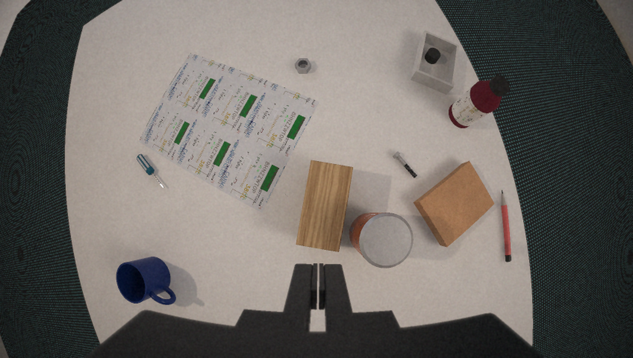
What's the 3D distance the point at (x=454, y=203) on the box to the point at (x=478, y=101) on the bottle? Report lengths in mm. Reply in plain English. Straight-line distance, the point at (x=454, y=203) on the box to the point at (x=478, y=101) on the bottle: 166 mm.
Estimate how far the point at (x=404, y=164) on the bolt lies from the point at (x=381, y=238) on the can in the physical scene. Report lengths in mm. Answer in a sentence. The direct distance between the point at (x=381, y=238) on the can and the point at (x=404, y=164) on the bolt works out to 169 mm.
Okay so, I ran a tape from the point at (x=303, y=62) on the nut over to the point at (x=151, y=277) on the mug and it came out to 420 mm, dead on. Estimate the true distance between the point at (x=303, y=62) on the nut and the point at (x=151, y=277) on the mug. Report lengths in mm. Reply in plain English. Straight-line distance, the point at (x=303, y=62) on the nut to the point at (x=151, y=277) on the mug: 420 mm.
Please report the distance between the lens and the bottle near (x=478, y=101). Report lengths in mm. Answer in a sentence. The bottle near (x=478, y=101) sits 311 mm from the camera.
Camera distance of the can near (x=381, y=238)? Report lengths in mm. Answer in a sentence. The camera depth at the can near (x=381, y=238) is 269 mm.
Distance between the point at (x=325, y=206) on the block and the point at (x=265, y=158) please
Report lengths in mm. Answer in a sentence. A straight line from the point at (x=325, y=206) on the block to the point at (x=265, y=158) would be 134 mm long.
